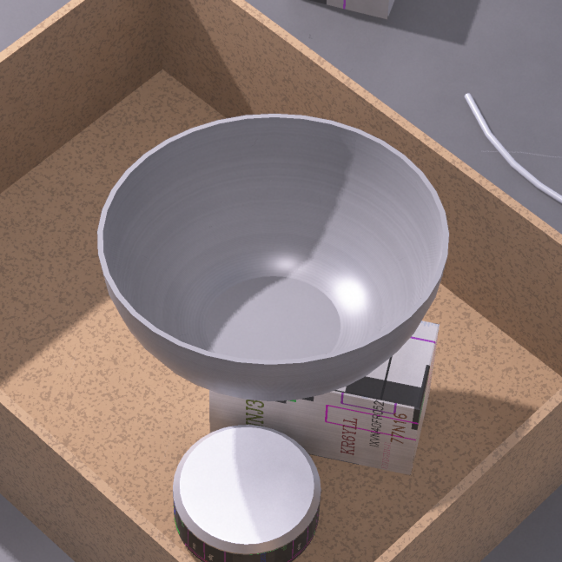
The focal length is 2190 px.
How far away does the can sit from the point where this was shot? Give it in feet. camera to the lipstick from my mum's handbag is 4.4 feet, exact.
4.1 feet
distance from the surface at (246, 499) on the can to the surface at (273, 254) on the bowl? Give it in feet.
0.5 feet
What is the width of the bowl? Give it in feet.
0.6 feet
